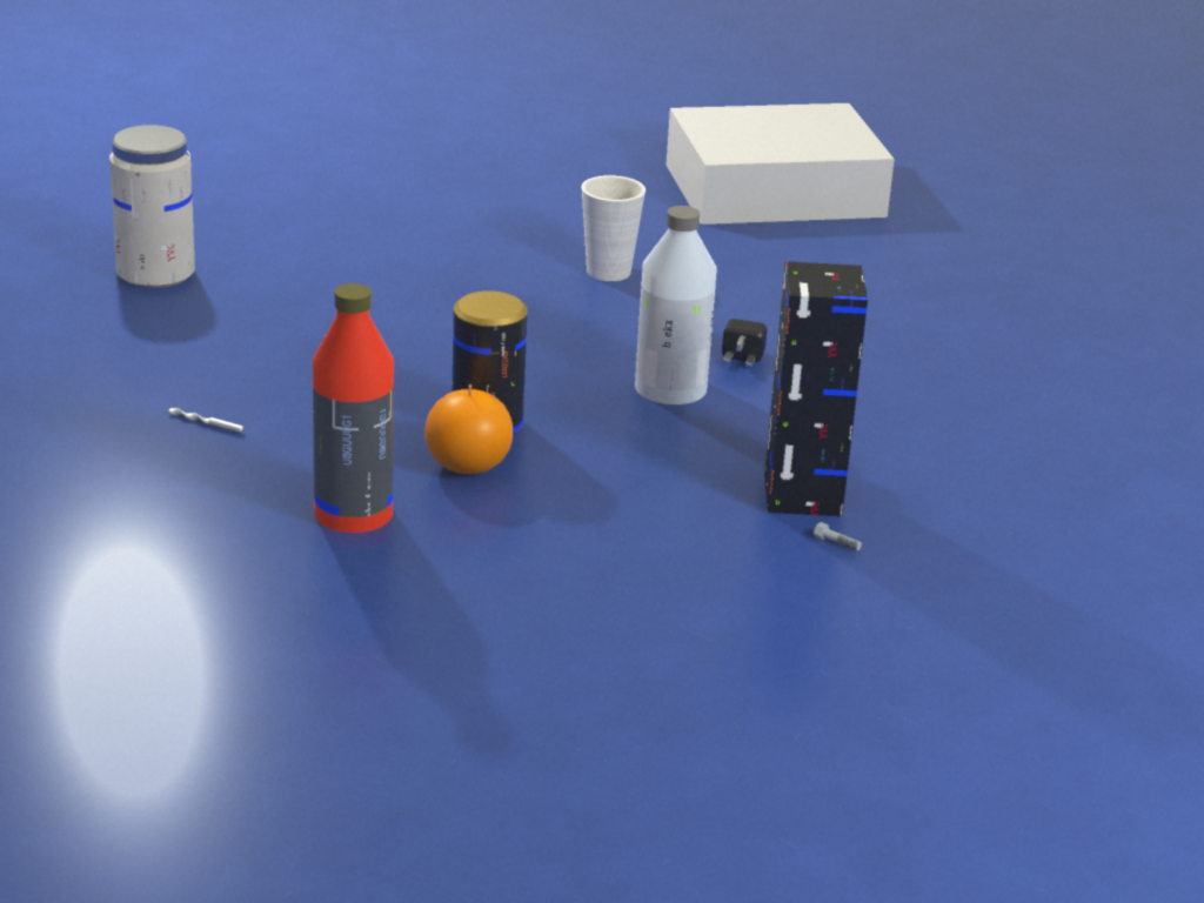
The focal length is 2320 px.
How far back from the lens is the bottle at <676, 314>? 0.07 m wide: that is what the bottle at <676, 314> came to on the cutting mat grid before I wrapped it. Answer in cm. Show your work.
Actual span ≈ 7.0 cm, as given
Opposite edges: (641, 302), (712, 307)
Span in pixels = √((712 − 641)² + (307 − 302)²) = 71 px
Depth = focal length × actual span ÷ span in pixels = 2320 × 7.0 ÷ 71 = 228.7 cm
